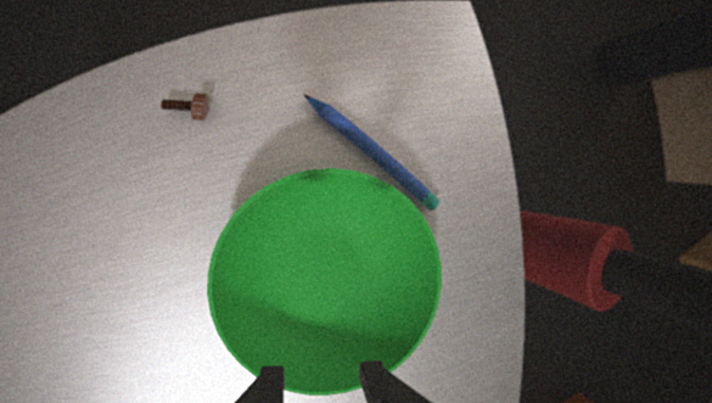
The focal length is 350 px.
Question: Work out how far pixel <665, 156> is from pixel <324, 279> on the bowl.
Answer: 222.7 cm

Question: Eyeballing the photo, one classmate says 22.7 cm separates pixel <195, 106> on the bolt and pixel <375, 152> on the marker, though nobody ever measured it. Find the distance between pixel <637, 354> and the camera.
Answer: 155.2 cm

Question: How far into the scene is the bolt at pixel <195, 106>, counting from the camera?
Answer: 21 cm

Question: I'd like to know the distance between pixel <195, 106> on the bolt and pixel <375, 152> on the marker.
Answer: 12.8 cm

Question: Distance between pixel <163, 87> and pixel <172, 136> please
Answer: 4 cm

